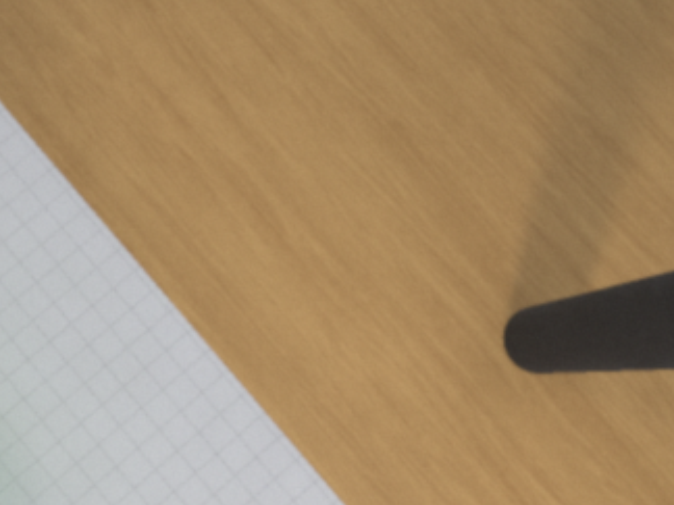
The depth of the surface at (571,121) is 105.2 cm.
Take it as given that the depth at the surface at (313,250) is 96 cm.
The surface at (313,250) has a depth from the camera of 96 cm.
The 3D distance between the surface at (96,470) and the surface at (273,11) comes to 84.9 cm.
